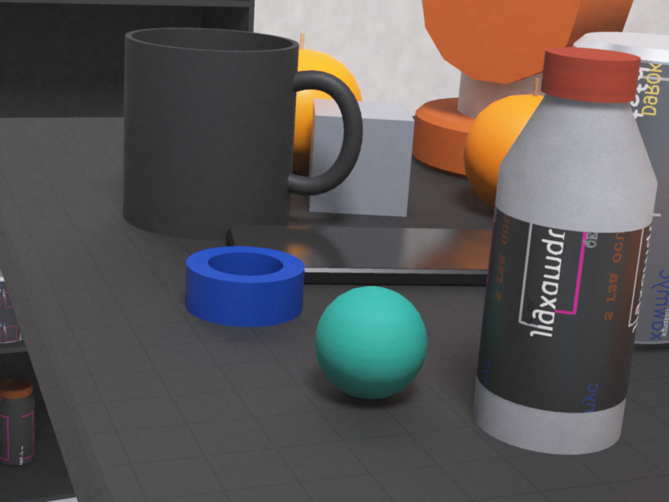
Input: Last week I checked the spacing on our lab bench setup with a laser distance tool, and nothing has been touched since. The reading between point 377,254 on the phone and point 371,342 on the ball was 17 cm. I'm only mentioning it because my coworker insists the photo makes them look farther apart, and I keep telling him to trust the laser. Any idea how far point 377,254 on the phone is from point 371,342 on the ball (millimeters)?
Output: 170
